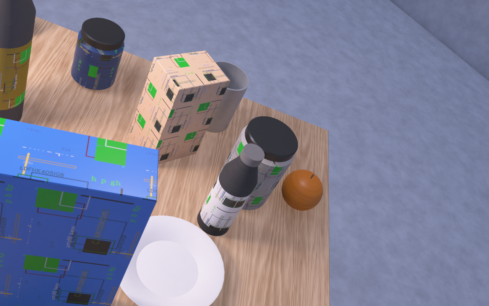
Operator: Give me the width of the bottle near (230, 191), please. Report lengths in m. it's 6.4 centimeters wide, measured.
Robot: 0.064
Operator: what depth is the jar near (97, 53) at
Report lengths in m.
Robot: 1.076
